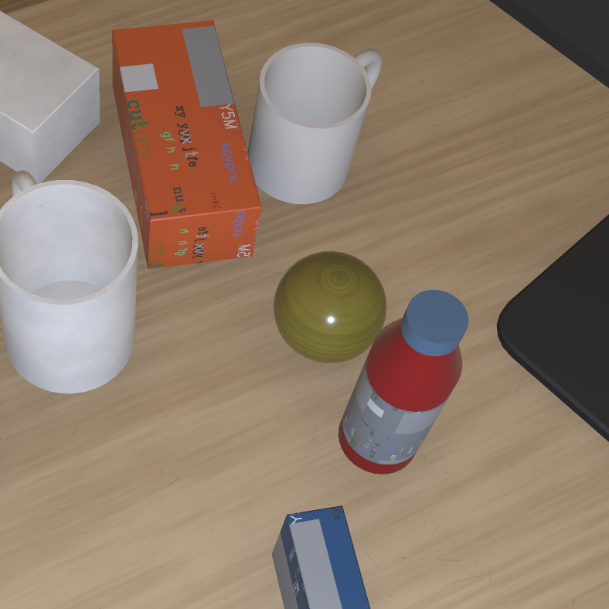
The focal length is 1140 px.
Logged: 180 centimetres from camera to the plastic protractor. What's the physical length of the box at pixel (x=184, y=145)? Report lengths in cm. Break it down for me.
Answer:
Depth ≈ 74.0 cm
Opposite edges: (163, 25), (209, 261)
Apparent size = √((209 - 163)² + (261 - 25)²) = 240 px
Real size = depth · apparent size / focal length = 74.0 · 240 / 1140 = 15.6 cm
